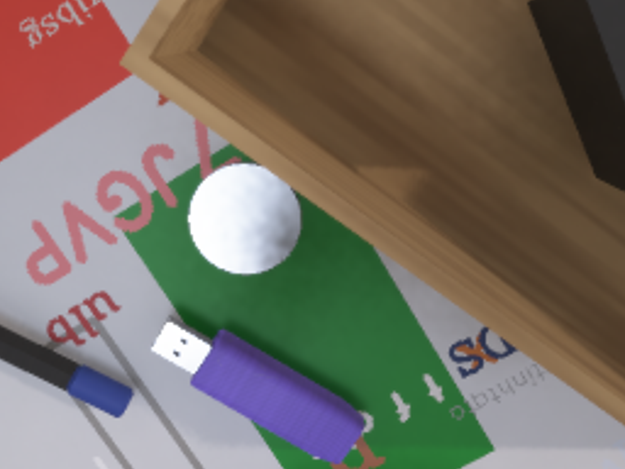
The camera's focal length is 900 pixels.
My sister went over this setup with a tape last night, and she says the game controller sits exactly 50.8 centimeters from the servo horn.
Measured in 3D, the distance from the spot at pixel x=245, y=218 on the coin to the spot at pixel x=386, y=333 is 4.4 centimeters.
